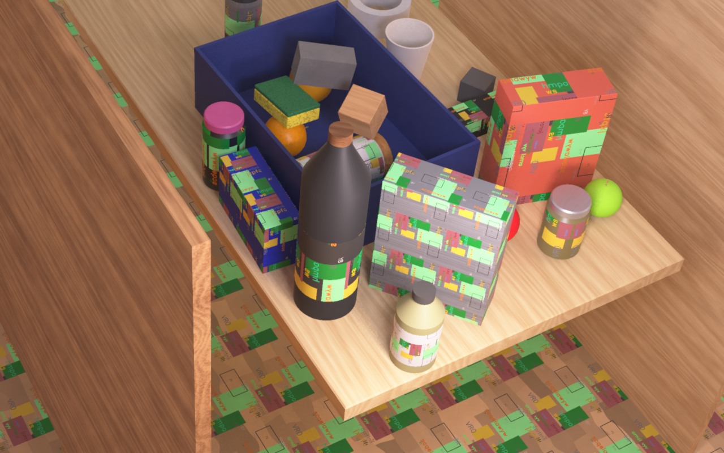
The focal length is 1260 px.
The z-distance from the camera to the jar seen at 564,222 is 1.77 m.
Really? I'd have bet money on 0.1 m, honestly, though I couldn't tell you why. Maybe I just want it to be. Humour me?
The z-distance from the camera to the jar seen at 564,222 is 1.77 m.
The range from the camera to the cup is 2.09 m.
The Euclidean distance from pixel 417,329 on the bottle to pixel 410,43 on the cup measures 0.65 m.
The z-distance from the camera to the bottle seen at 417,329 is 1.6 m.
